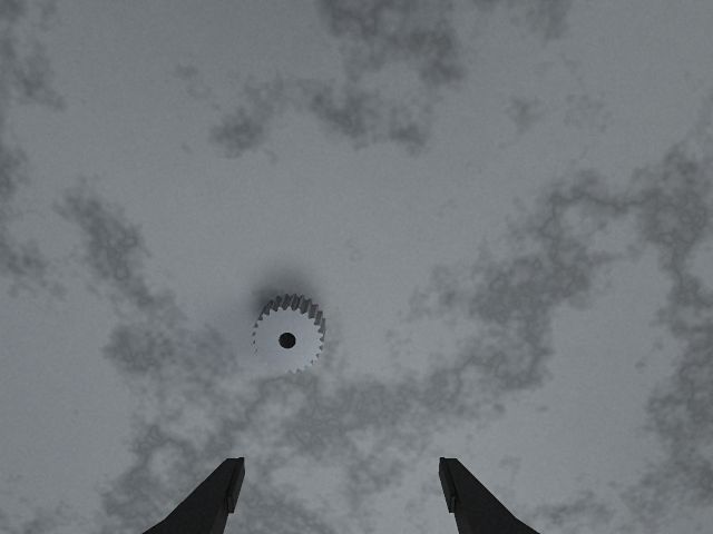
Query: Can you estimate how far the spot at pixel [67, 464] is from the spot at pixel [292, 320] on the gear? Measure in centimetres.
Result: About 15.6 cm
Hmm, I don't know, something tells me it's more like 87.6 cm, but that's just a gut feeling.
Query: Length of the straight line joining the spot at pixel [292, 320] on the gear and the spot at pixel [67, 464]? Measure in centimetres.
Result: About 15.6 cm
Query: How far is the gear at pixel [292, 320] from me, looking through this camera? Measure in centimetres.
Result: About 22.8 cm
